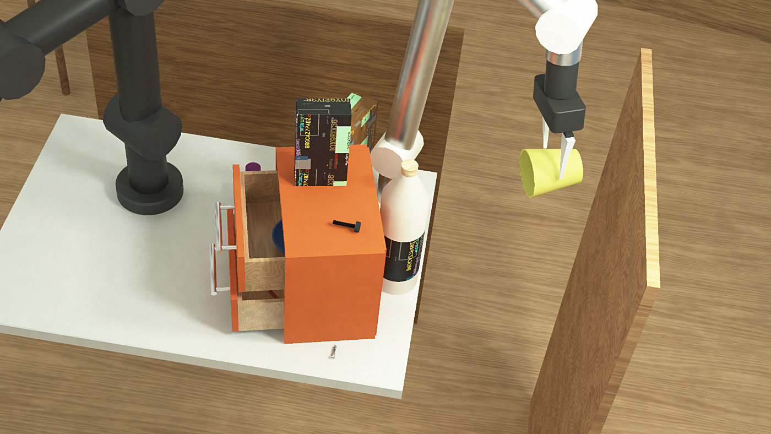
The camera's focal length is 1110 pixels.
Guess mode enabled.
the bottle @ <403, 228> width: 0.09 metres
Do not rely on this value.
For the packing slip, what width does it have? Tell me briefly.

0.08 metres wide.

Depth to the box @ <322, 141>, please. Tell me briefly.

The box @ <322, 141> sits about 1.91 metres away.

